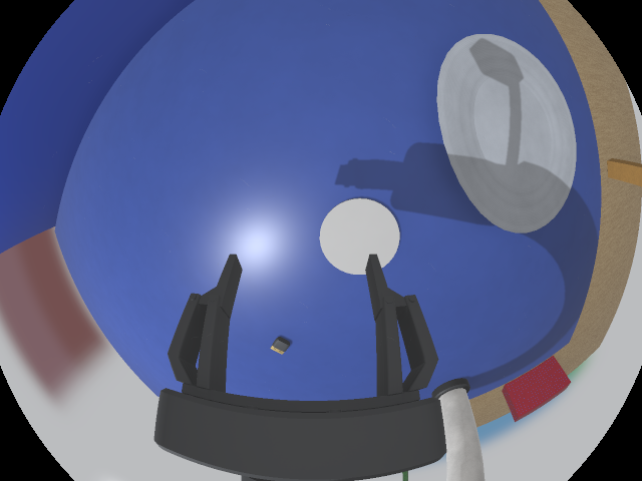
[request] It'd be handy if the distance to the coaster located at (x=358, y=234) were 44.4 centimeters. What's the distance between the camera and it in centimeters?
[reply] 24.6 centimeters
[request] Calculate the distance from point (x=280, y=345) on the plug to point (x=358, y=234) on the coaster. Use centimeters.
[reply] 22.4 centimeters
